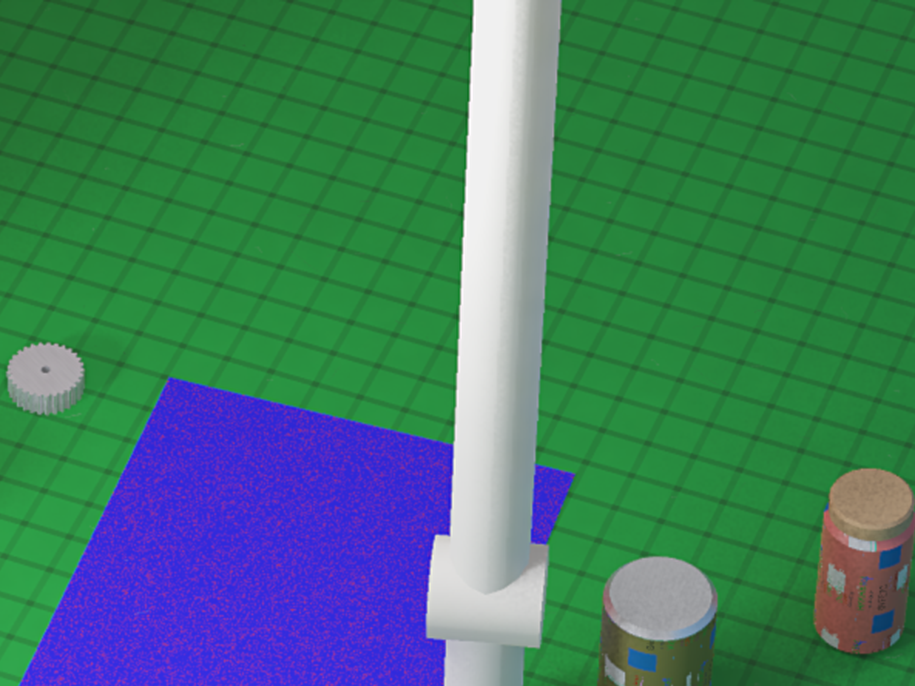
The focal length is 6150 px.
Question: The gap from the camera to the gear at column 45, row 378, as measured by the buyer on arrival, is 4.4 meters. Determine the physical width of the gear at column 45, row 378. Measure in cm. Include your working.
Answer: Depth = 440.0 cm (given)
Edges: (8, 378), (84, 378)
Size in the image = 84 - 8 = 76 px
True size = depth × size in the image / focal length = 440.0 × 76 / 6150 = 5.4 cm
